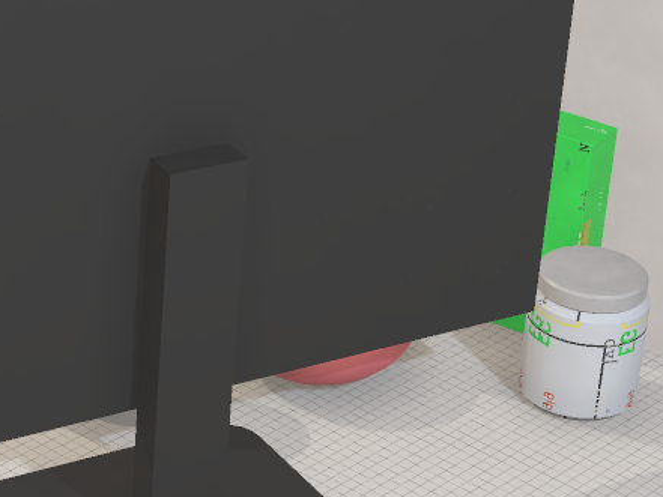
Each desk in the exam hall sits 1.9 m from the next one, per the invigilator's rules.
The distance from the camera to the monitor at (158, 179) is 1.6 m.
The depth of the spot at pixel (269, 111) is 1.6 m.
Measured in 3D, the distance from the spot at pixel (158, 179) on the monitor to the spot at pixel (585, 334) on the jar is 0.4 m.
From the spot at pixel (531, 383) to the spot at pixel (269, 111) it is 0.4 m.
